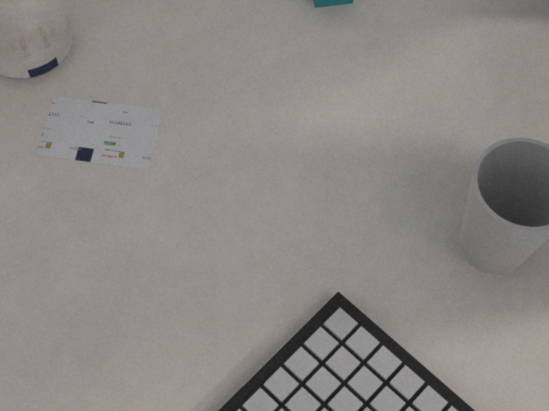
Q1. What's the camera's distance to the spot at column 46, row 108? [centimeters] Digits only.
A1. 68

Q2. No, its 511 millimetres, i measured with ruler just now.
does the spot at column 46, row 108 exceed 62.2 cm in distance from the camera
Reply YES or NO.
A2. NO.

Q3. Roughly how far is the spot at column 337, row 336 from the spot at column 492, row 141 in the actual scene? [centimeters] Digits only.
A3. 15.4

